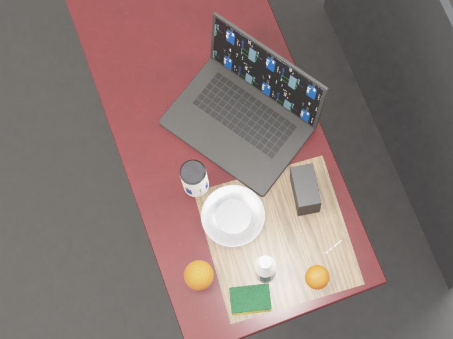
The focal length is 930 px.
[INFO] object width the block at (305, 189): 0.06 meters.
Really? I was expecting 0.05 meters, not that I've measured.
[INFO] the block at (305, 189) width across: 0.06 meters.
